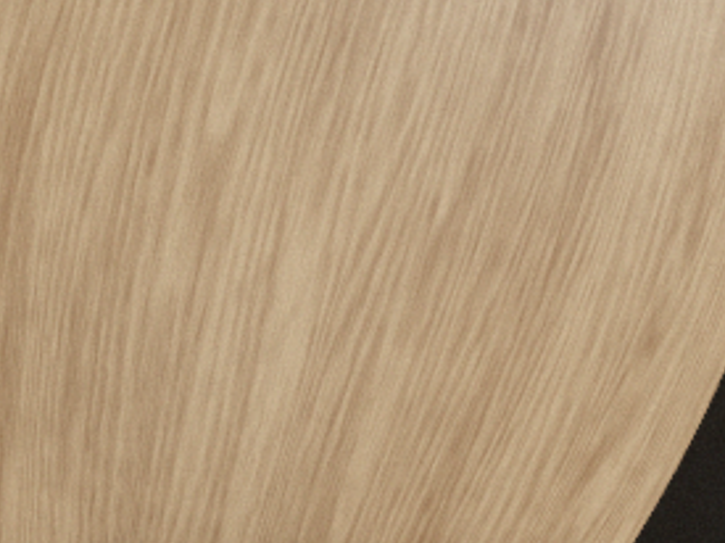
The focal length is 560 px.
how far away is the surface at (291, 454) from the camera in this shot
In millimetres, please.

167

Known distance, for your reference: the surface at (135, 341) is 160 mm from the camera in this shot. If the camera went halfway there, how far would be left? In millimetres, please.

80

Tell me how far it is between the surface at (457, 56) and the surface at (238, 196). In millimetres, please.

74

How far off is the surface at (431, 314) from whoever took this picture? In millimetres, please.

167

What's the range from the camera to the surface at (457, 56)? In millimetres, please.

153

